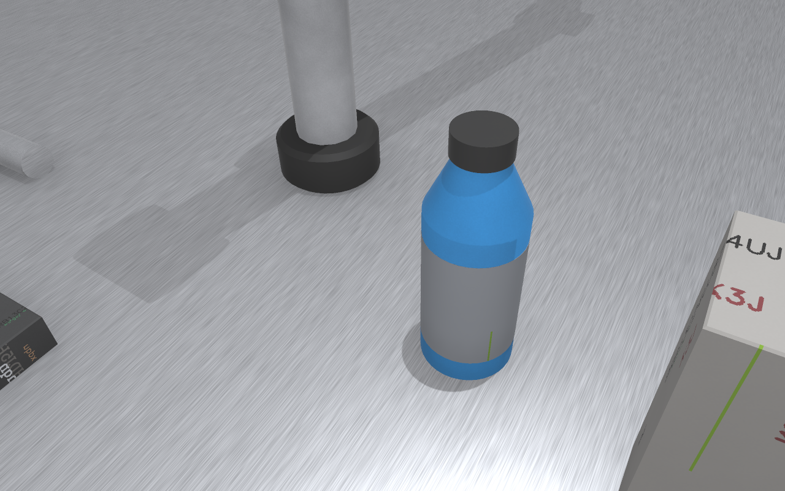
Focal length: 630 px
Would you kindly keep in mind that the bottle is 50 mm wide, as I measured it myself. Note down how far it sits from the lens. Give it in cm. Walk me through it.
Actual span: about 5.0 cm (given)
Edge pixels: (421, 244), (528, 246)
Span in the image = sqrt((528 - 421)^2 + (246 - 244)^2) = 107 px
Depth = focal length * actual span / span in the image = 630 * 5.0 / 107 = 29.4 cm
